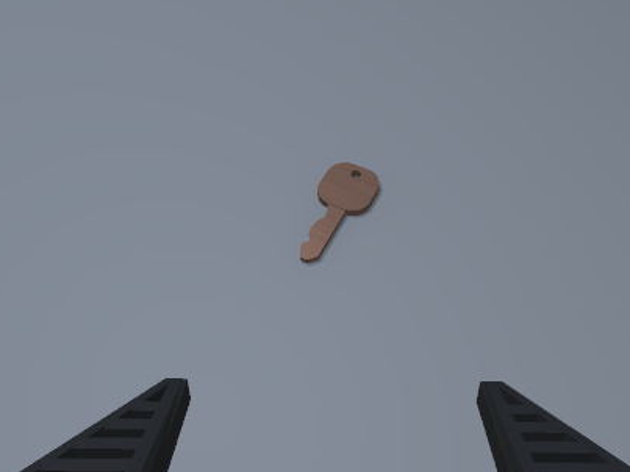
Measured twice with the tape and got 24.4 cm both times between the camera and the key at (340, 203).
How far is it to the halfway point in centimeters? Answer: 12.2 cm
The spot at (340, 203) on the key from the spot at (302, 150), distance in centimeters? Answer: 4.1 cm
